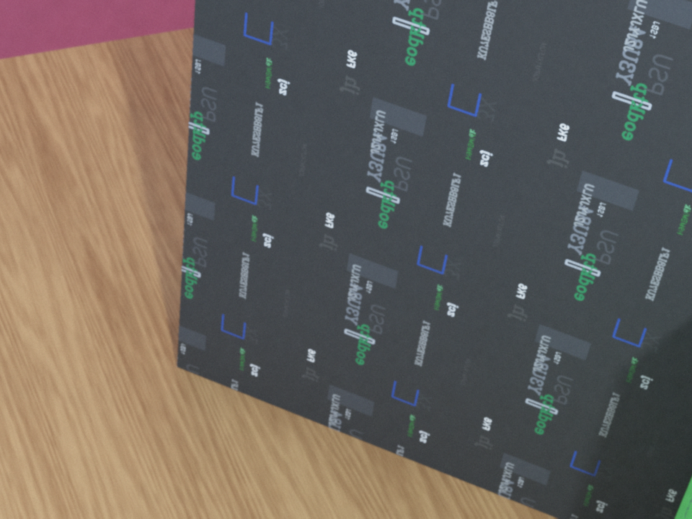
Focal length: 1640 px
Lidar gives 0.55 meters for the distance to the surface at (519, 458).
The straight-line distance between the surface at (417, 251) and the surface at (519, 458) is 0.089 meters.
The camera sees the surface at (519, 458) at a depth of 0.55 meters.
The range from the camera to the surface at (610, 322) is 0.494 meters.
